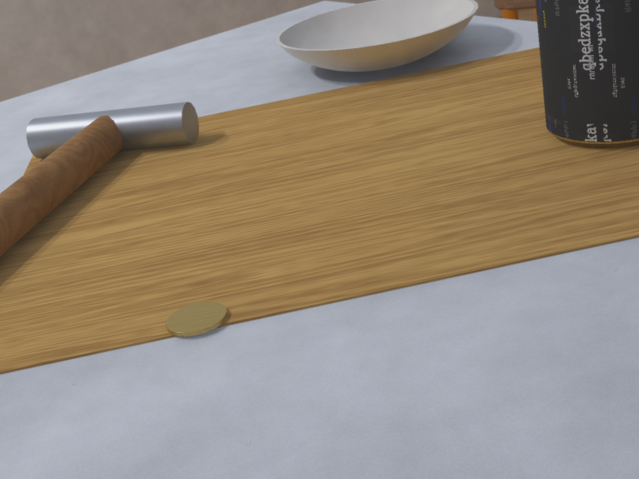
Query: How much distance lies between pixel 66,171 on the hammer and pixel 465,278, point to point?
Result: 0.266 metres
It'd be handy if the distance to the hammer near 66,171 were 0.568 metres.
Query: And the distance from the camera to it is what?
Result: 0.565 metres
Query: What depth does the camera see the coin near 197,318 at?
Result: 0.406 metres
